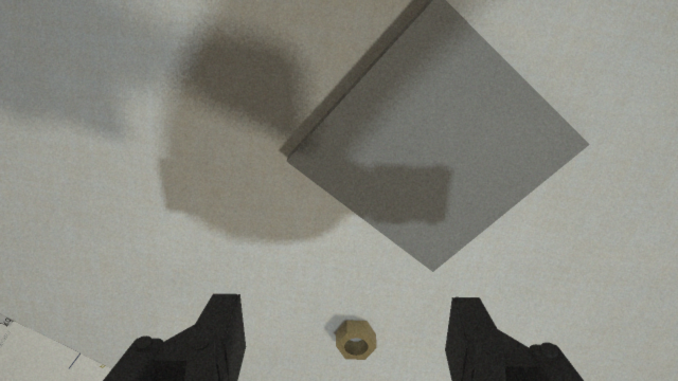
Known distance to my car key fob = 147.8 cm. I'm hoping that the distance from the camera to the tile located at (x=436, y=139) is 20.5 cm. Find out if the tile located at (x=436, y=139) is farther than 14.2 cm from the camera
Yes

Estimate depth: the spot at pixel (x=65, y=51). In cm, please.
20.7 cm

